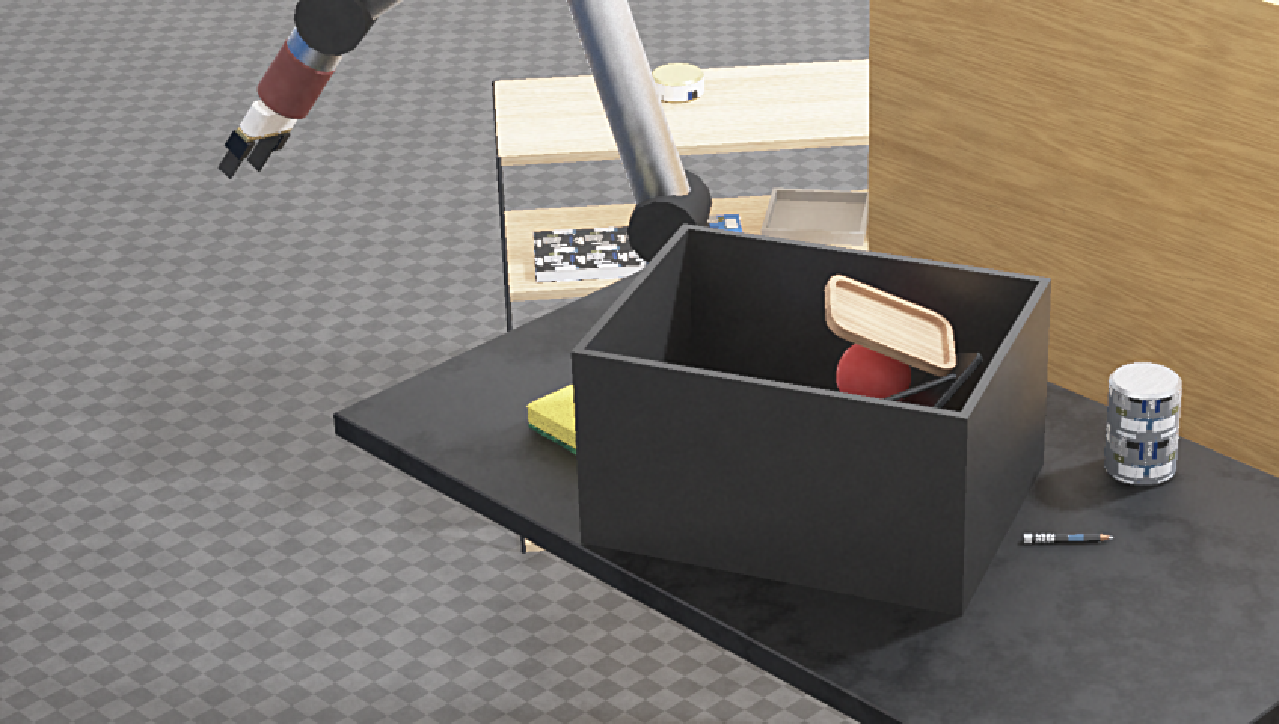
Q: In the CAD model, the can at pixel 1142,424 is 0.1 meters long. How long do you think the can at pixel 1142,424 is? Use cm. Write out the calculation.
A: Actual size = 10.0 cm (your figure)
No estimate is needed, so the answer is 10.0 cm.
